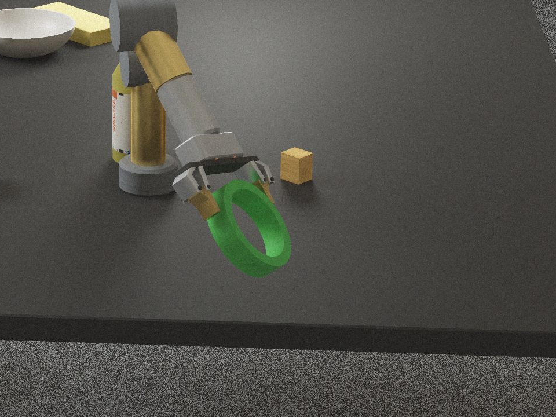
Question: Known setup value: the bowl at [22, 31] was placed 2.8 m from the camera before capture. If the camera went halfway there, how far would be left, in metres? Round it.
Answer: 1.4 m

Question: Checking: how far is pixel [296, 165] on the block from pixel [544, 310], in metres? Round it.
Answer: roughly 0.4 m

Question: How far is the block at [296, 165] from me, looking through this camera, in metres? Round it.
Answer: roughly 2.3 m

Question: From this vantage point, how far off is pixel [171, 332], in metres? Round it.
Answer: roughly 1.9 m

